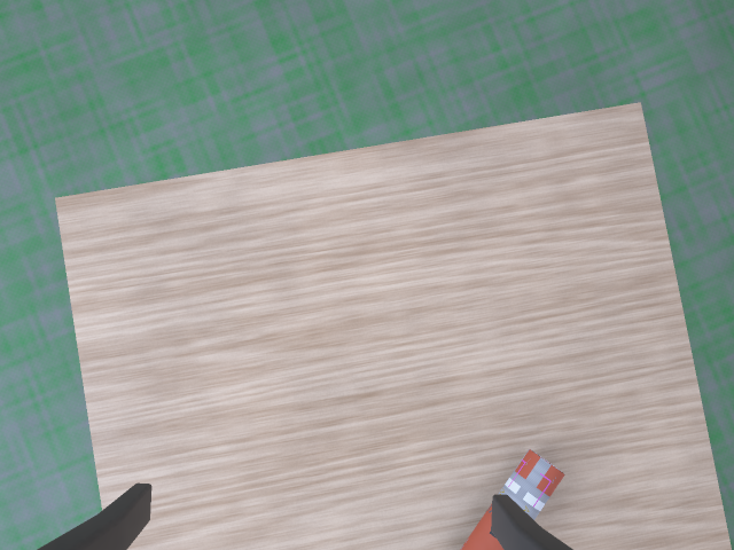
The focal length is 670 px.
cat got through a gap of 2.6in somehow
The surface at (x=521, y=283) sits 12.2in from the camera.
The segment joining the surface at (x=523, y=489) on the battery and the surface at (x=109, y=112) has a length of 9.8in.
